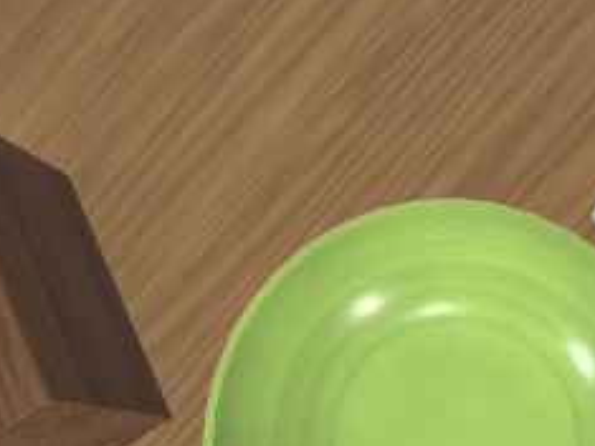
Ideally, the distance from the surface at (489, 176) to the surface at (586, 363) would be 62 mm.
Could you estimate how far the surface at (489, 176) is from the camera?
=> 249 mm from the camera.
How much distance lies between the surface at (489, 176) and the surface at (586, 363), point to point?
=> roughly 69 mm
